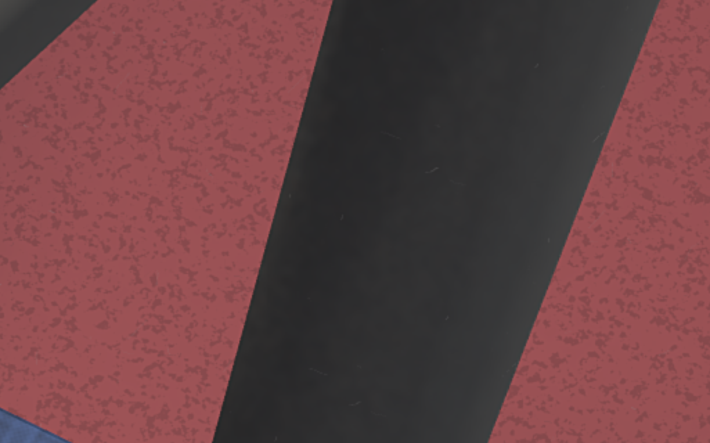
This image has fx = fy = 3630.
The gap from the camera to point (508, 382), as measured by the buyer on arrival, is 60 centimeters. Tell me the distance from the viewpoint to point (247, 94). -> The depth is 183.7 centimeters.
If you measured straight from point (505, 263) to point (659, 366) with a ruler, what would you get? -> Straight line: 121.4 centimeters.
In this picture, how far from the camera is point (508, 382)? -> No need to estimate: it's 60 centimeters.
